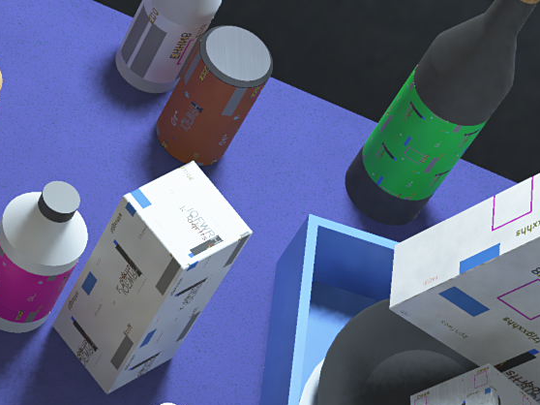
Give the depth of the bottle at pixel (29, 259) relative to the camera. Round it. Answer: roughly 1.7 metres
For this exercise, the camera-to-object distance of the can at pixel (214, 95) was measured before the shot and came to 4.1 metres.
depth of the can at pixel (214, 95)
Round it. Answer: 4.1 metres
